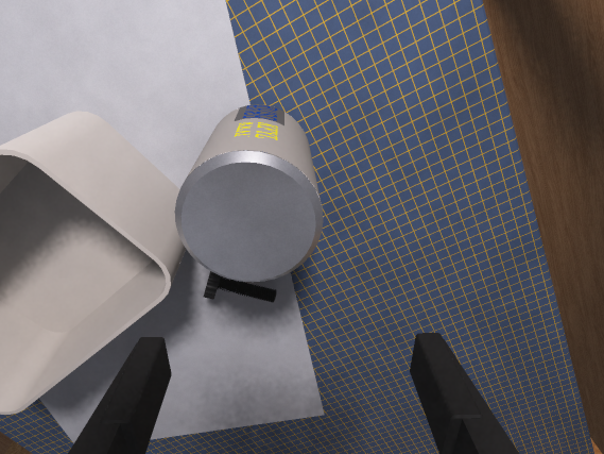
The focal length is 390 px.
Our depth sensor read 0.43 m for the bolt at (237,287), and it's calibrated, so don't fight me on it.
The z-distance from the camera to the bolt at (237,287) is 0.43 m.
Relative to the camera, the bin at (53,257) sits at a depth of 0.425 m.
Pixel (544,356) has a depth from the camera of 0.543 m.
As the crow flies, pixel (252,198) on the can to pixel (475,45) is 0.253 m.
